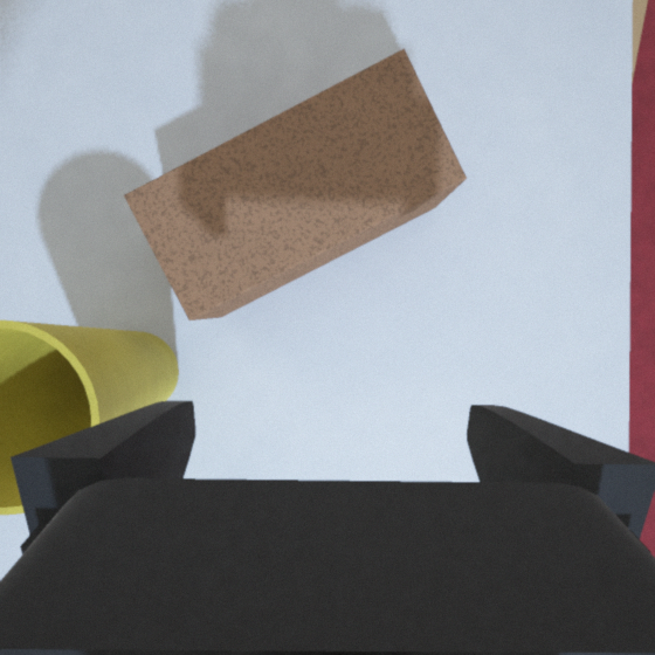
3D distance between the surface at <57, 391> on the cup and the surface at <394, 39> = 28.7 centimetres
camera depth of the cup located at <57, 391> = 22.7 centimetres
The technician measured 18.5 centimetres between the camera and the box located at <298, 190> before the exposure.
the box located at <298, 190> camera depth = 18.5 centimetres
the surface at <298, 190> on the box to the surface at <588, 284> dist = 18.2 centimetres
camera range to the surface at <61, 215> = 24.4 centimetres
